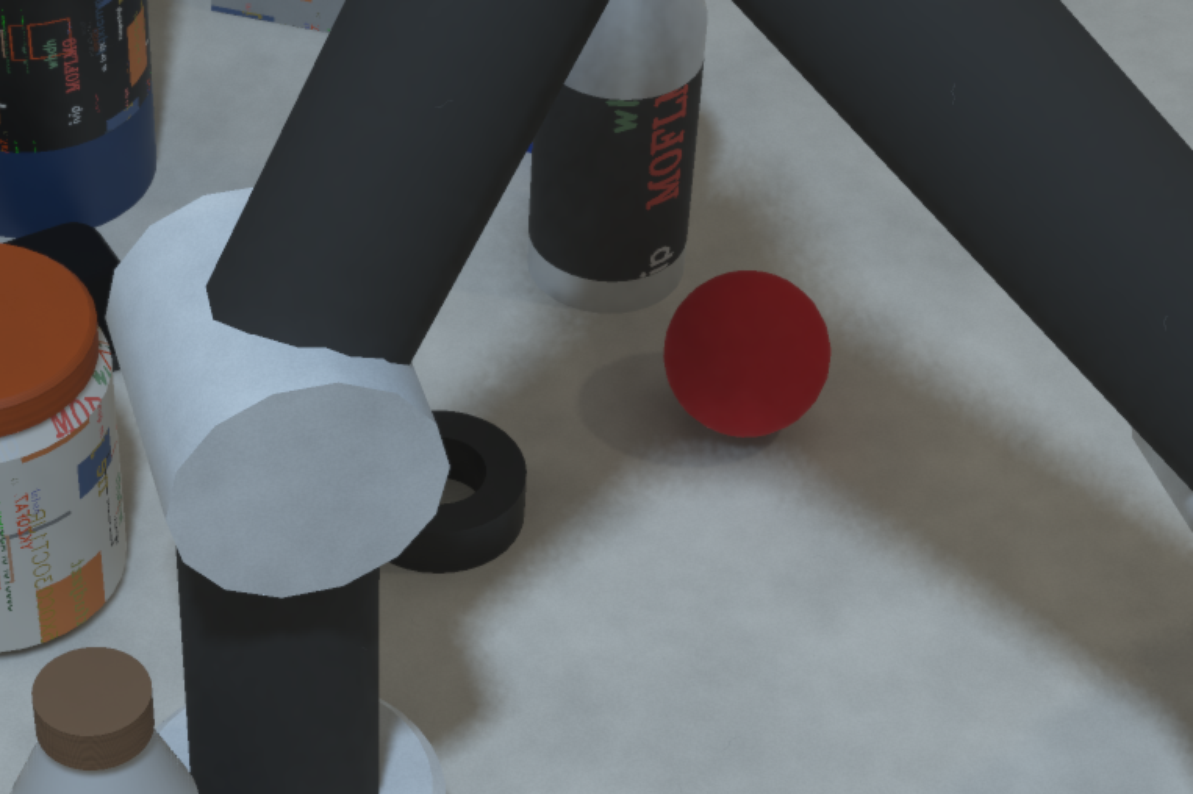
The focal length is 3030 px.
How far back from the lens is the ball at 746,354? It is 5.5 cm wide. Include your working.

Real span ~ 5.5 cm, as given
Endpoints: (673, 316), (819, 389)
Span in pixels = sqrt((819 - 673)**2 + (389 - 316)**2) = 163 px
Distance = focal length * real span / span in pixels = 3030 * 5.5 / 163 = 102.2 cm
